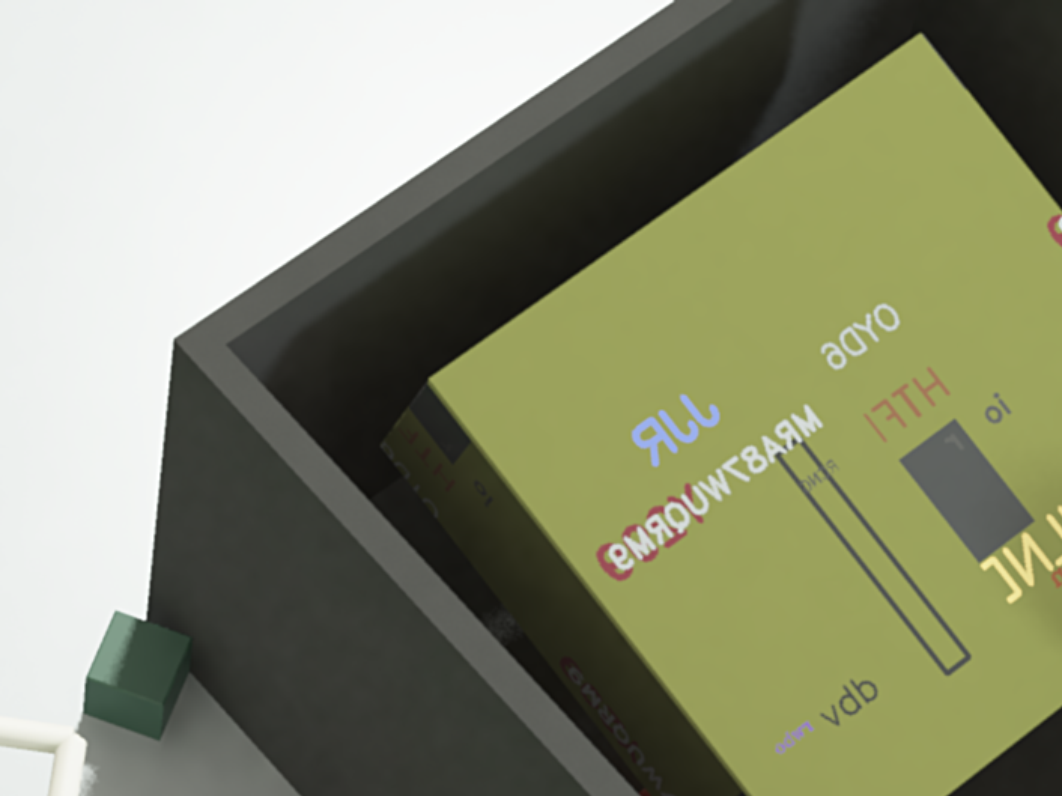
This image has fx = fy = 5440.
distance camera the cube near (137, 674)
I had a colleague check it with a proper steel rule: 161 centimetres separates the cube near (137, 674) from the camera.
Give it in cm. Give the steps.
Depth = 161.0 cm (your figure)
No estimate is needed, so the answer is 161.0 cm.
